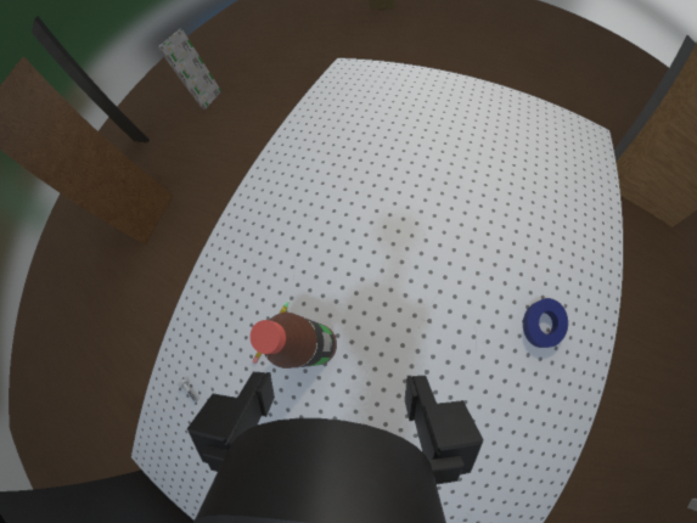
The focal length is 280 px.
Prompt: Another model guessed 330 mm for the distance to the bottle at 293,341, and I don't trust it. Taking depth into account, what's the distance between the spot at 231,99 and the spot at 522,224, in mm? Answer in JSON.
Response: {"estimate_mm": 2108}

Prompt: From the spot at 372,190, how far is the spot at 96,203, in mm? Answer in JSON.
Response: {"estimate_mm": 1466}

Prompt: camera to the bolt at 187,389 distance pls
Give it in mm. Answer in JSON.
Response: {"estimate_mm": 365}

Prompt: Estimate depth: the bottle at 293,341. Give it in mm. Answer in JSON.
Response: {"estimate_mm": 246}

